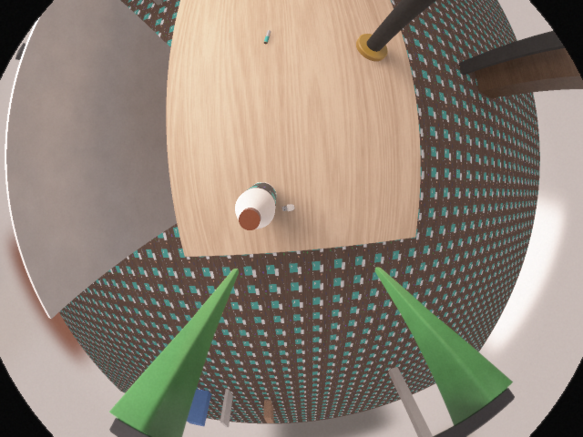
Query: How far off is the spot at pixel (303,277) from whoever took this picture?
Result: Close to 152.6 cm.
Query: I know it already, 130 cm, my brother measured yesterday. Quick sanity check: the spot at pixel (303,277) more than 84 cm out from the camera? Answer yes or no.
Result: Yes
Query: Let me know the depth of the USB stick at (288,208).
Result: 40.8 cm.
